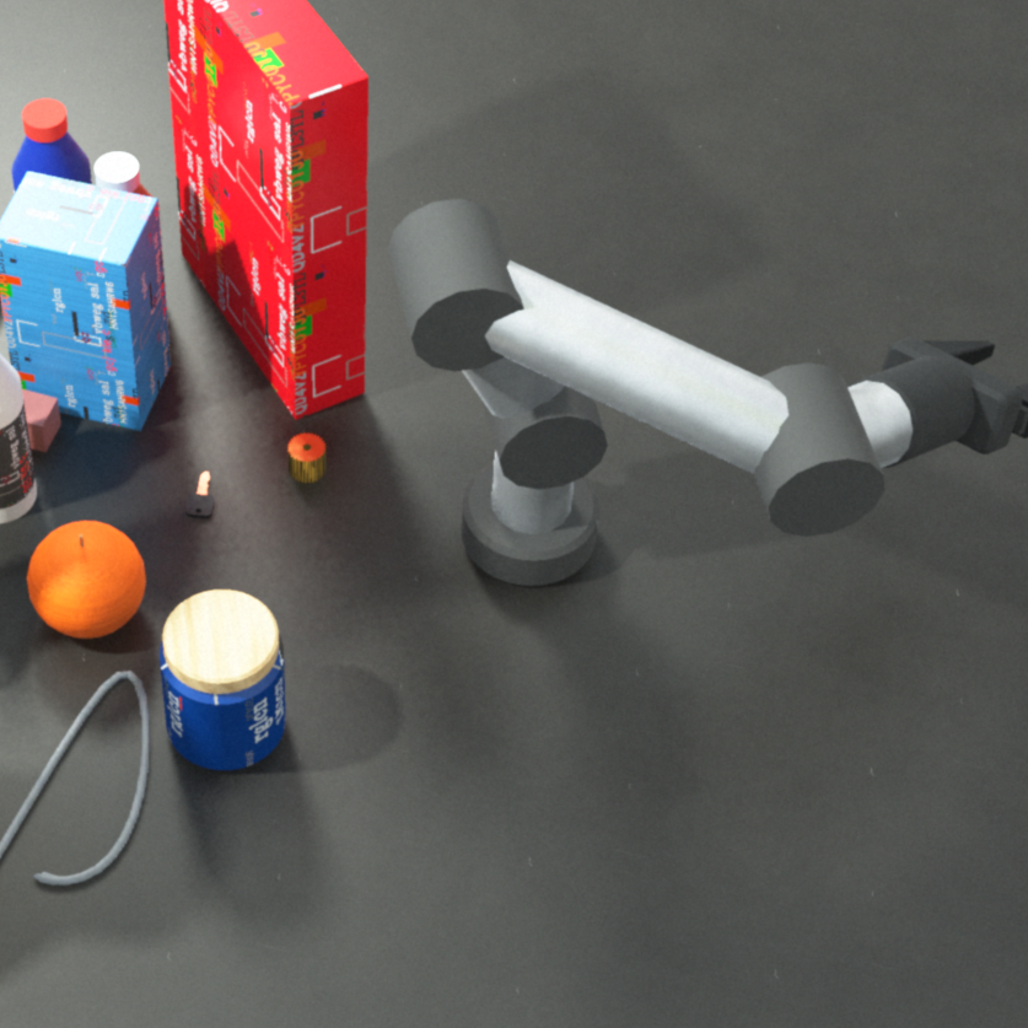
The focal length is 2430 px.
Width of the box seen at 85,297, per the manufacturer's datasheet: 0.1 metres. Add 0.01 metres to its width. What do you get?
0.11 metres
